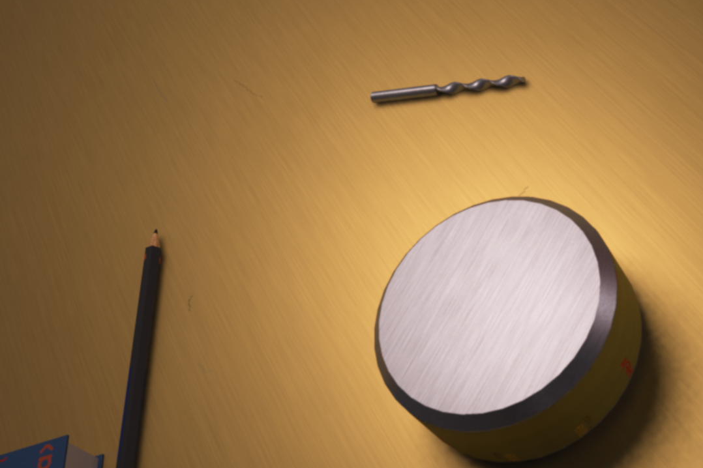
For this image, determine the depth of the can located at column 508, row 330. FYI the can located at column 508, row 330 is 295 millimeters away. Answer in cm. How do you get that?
Depth ≈ 29.5 cm (your figure)
No estimate is needed, so the answer is 29.5 cm.
